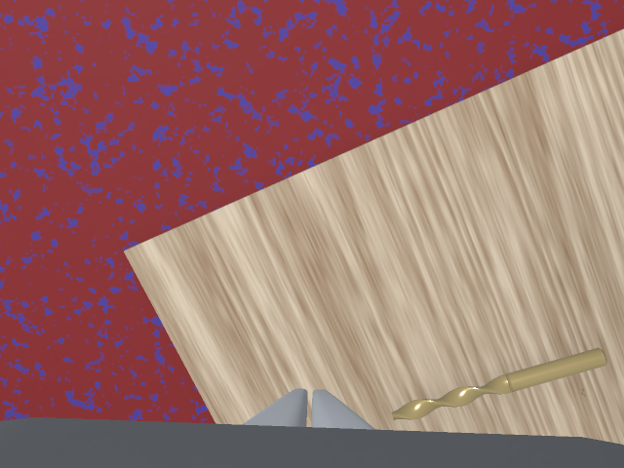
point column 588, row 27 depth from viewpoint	5.7 in
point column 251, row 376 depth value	6.4 in
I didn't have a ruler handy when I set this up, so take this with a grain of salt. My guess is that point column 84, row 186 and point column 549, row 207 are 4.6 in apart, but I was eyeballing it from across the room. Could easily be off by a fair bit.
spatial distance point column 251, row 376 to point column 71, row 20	3.8 in
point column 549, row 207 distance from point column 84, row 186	4.5 in
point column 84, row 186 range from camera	5.9 in
